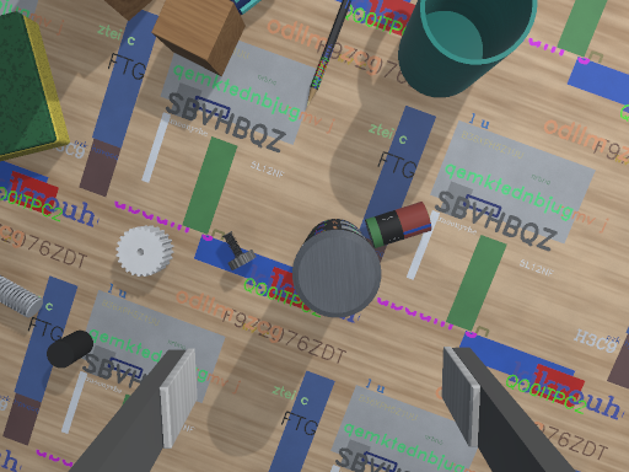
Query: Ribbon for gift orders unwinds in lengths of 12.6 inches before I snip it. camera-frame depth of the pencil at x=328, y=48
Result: 14.8 inches
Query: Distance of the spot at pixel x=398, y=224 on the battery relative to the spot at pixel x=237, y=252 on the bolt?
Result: 5.4 inches
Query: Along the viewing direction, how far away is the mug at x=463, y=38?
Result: 14.7 inches
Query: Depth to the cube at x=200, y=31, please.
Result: 13.4 inches
